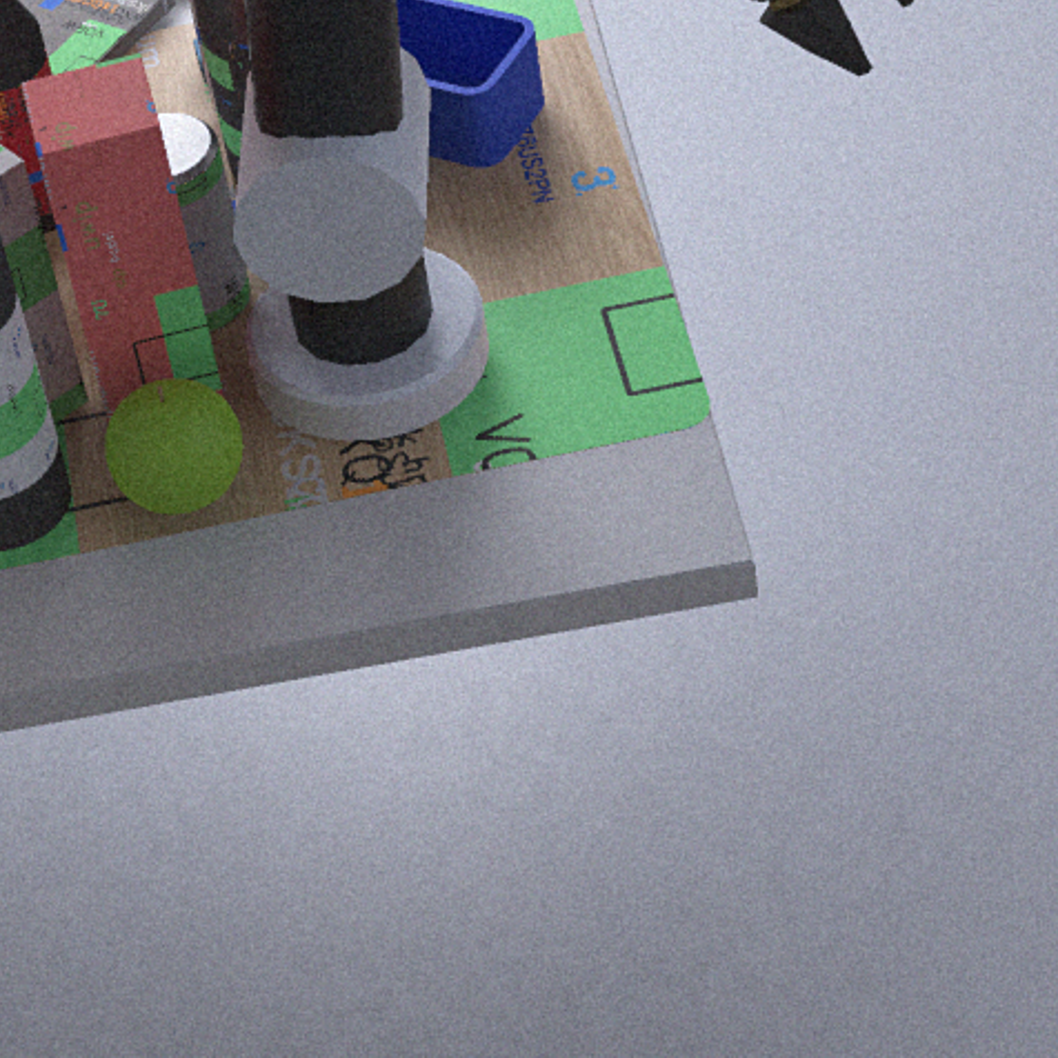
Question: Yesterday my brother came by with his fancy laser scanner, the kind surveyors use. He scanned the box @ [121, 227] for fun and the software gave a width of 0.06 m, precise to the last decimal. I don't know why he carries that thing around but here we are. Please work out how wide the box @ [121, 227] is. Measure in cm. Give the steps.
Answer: Actual span = 6.0 cm, as given
There's nothing to calculate: the width is 6.0 cm.
